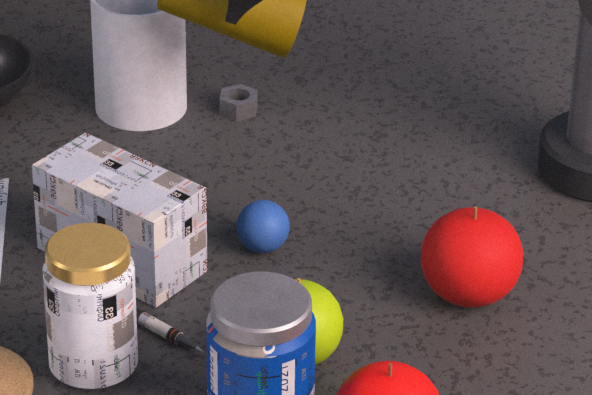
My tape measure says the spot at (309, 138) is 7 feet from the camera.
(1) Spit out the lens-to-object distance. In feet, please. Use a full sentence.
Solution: The distance from the camera to the spot at (309, 138) is 7 feet.
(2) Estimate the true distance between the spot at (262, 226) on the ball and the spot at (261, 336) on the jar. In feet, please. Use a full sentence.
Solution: The Euclidean distance from the spot at (262, 226) on the ball to the spot at (261, 336) on the jar measures 1 foot.
